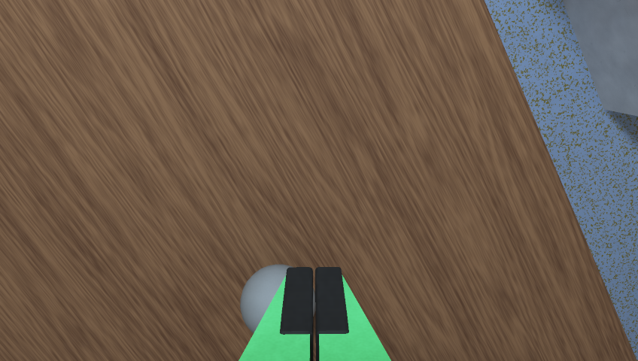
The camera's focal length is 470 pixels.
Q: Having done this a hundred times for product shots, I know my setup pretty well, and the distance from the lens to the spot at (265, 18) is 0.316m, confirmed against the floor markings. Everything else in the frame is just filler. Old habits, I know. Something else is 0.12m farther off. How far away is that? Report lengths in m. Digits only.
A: 0.436
